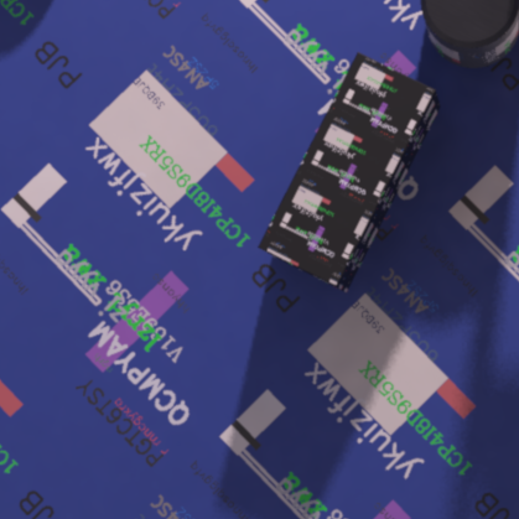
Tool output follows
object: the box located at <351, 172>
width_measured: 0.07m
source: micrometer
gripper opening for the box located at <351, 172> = 0.07m
